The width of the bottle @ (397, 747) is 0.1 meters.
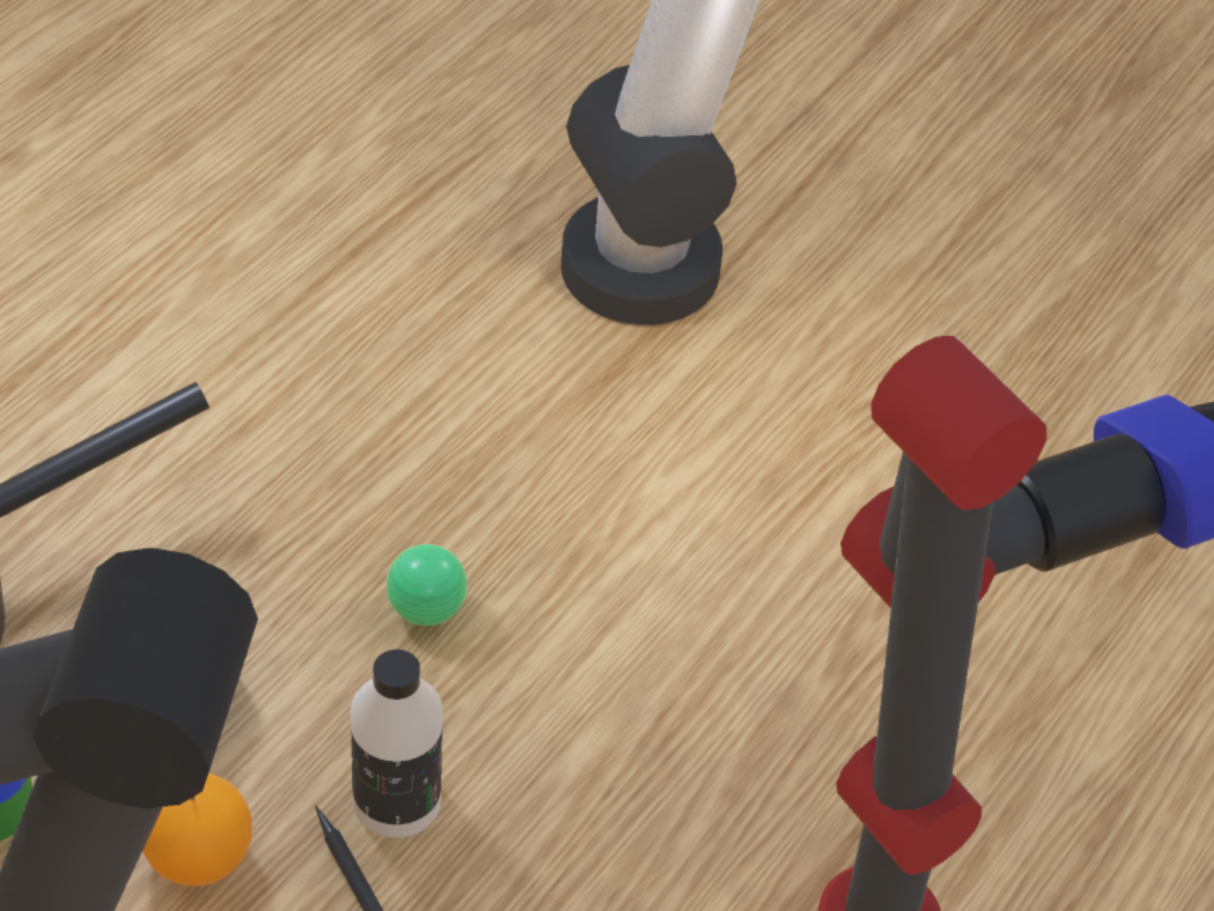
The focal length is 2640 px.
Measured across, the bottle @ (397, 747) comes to 0.1 meters.
